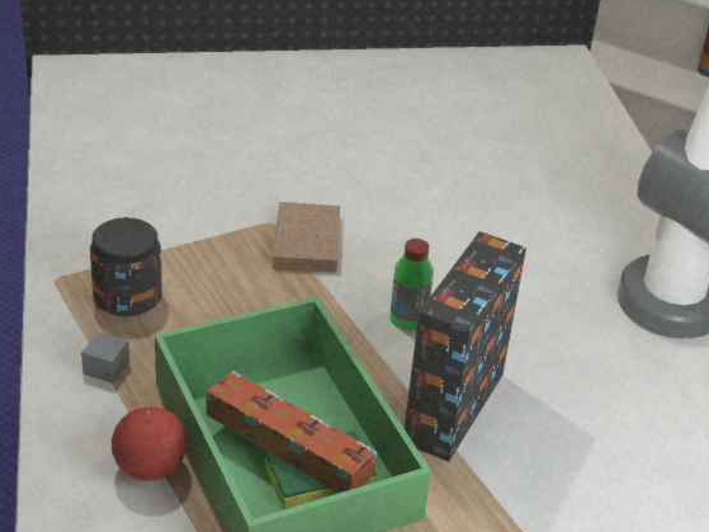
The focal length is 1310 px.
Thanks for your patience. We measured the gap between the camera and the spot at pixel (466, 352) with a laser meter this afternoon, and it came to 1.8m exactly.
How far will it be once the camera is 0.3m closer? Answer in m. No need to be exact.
1.5
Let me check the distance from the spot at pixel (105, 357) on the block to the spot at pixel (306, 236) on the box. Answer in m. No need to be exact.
0.5
